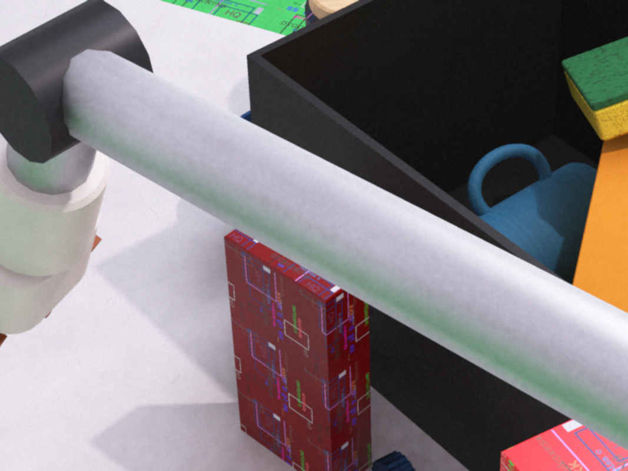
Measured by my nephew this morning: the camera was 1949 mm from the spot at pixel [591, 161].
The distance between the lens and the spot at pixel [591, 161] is 1949 mm.
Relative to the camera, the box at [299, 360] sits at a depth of 1546 mm.
